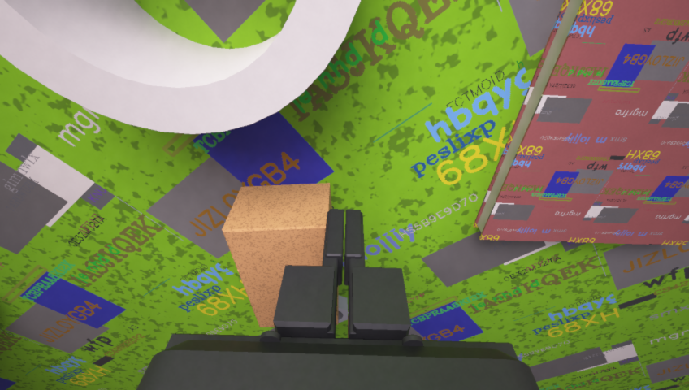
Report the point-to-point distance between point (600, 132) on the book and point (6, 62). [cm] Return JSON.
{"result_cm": 24.7}
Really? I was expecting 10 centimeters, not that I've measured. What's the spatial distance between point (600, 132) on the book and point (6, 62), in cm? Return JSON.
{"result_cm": 24.7}
